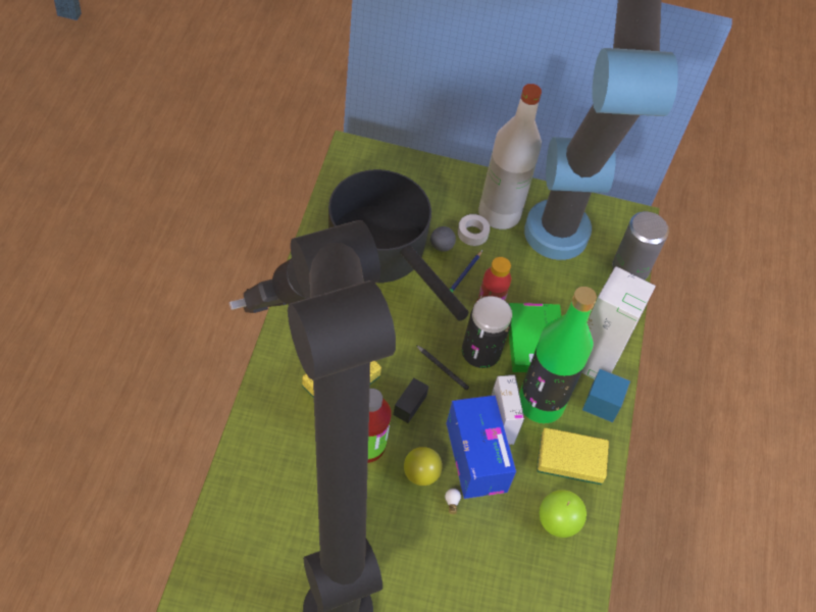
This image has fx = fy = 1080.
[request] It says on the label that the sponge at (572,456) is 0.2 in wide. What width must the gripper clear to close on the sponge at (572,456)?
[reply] Roughly 0.2 feet. The 0.2 in figure must have the wrong number or unit.
